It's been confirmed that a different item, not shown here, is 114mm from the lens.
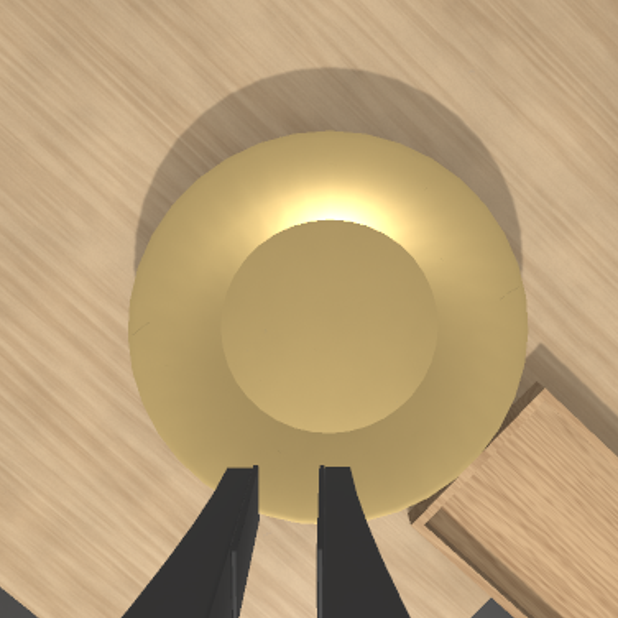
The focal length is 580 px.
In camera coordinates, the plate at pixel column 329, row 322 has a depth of 269mm.
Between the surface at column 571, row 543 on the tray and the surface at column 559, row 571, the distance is 15mm.
